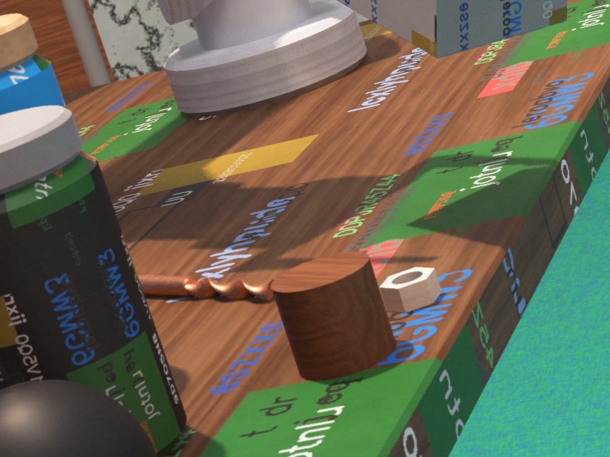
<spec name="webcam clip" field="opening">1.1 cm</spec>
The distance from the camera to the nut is 78.4 cm.
